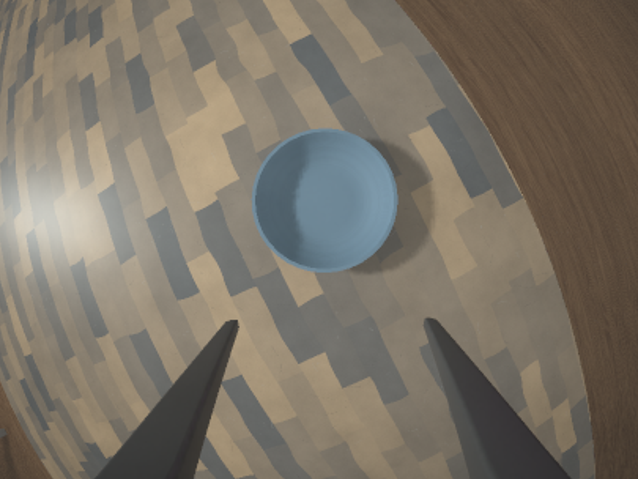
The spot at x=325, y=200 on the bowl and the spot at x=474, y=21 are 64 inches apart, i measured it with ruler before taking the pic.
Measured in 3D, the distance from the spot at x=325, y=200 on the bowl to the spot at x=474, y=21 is 64 inches.
